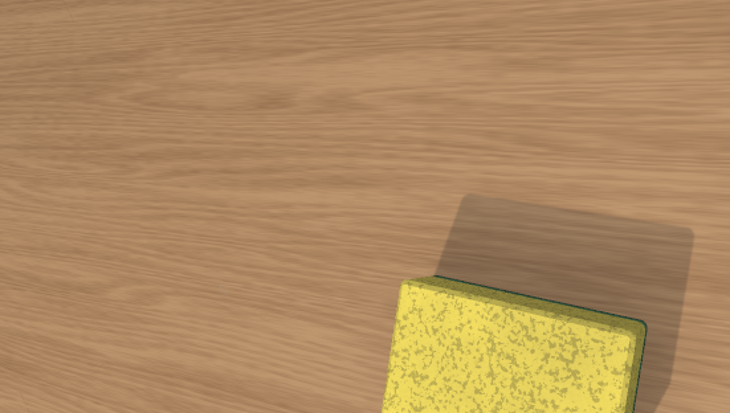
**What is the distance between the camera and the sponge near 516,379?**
28 centimeters.

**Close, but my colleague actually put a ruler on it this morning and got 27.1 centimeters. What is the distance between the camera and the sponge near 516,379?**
27.1 centimeters.

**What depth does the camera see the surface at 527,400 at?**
26.8 centimeters.

